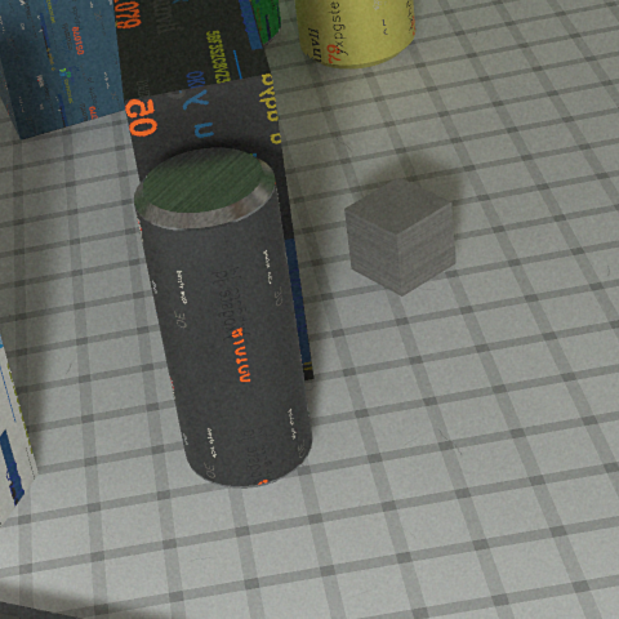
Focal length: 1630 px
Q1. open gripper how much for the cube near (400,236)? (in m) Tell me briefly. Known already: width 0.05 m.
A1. Based on your figure, 0.05 m.

